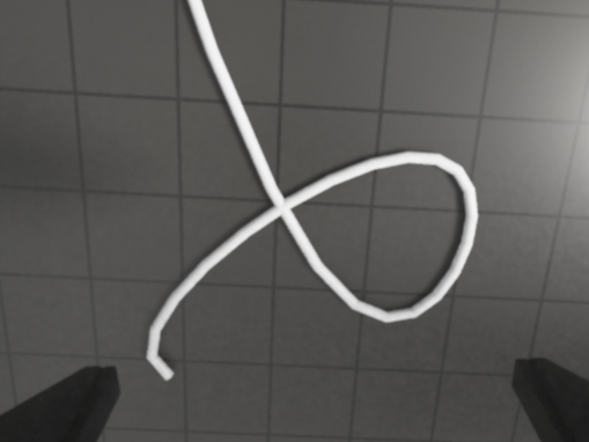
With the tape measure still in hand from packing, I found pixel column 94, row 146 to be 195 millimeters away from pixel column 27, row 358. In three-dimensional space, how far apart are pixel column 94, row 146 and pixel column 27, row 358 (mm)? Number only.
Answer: 195
